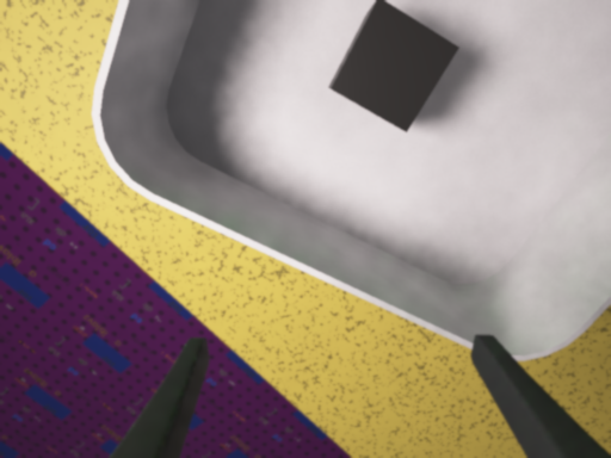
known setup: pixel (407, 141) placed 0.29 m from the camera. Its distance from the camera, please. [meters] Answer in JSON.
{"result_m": 0.29}
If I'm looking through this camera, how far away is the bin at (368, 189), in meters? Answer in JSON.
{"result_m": 0.3}
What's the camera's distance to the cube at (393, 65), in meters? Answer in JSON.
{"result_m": 0.22}
